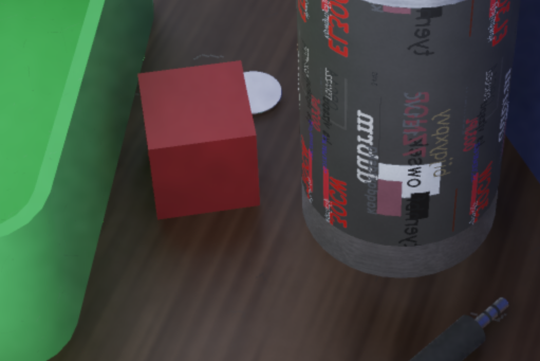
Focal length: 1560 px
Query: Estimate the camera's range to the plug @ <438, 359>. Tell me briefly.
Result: Somewhere near 43.4cm.
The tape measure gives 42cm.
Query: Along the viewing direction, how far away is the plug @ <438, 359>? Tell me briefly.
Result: 42cm, going by the figure you gave.
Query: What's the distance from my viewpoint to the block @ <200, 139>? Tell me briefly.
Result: 44.6cm.
